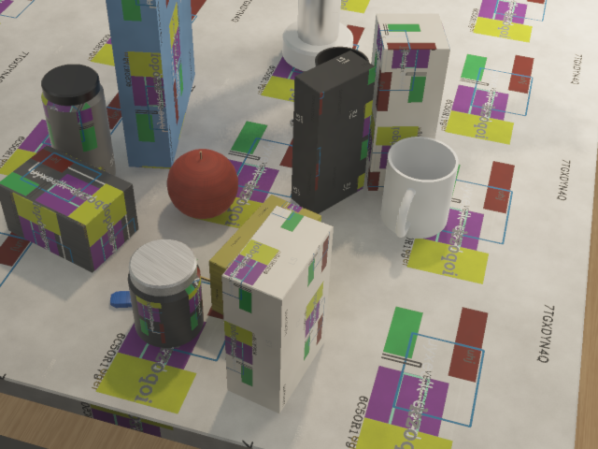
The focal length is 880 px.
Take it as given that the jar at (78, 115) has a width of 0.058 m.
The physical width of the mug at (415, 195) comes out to 0.068 m.
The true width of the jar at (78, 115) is 0.058 m.
